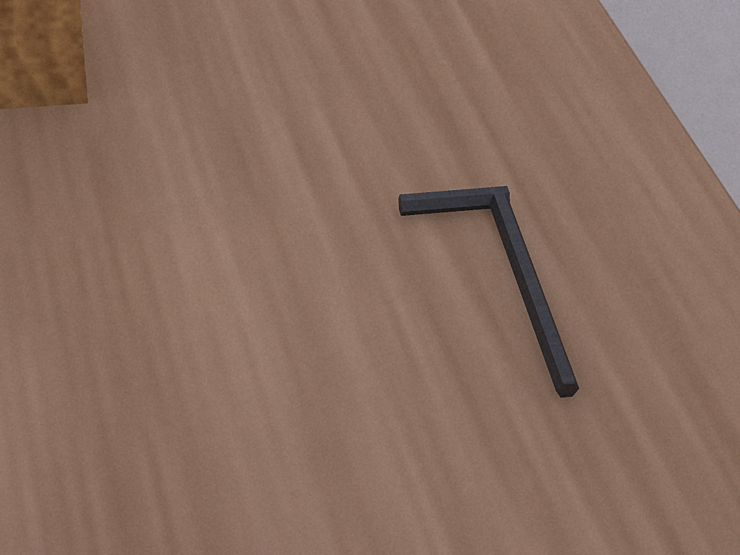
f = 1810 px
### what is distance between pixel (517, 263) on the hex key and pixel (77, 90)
approx 0.116 m

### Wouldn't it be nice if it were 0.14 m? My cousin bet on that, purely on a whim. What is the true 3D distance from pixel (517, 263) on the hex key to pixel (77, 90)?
0.116 m or so.

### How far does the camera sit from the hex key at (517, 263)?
Its depth is about 0.38 m.

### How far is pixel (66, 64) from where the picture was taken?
Depth: 0.419 m.

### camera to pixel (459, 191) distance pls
0.398 m or so.

